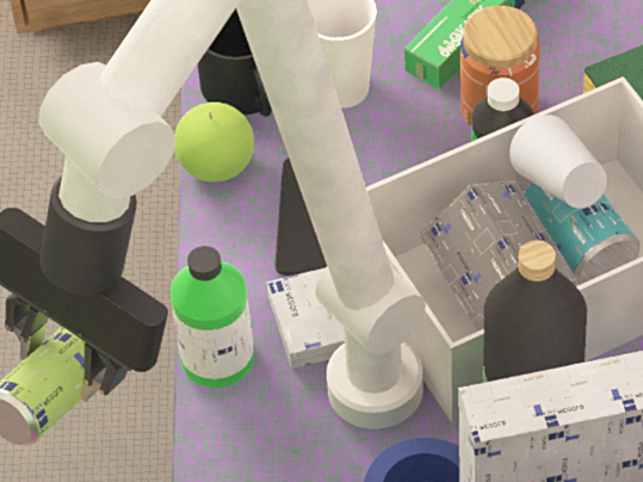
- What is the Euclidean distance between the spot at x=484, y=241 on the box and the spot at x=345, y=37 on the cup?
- I get 0.28 meters.
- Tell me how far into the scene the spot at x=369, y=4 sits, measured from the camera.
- It's roughly 2.61 meters from the lens.
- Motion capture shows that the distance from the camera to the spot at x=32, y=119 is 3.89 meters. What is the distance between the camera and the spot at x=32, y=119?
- 3.89 meters, as you mentioned.
